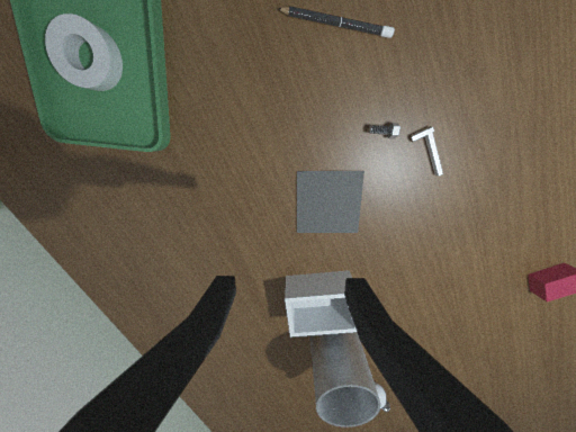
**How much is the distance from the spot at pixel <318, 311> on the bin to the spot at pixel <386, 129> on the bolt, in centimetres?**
27 cm.

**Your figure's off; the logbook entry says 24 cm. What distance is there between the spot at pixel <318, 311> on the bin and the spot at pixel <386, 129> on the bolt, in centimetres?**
24 cm.

